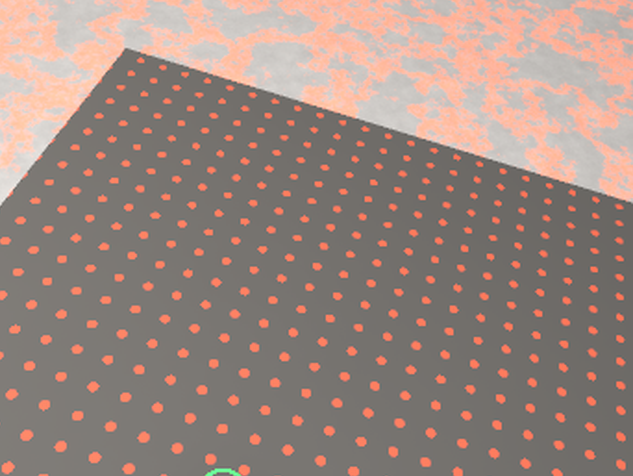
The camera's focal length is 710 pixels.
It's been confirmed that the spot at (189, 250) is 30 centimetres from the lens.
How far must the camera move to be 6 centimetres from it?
24 centimetres
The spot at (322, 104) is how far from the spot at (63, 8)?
55.3 centimetres
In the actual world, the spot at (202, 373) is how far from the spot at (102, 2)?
138 centimetres
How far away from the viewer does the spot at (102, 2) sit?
147.9 centimetres
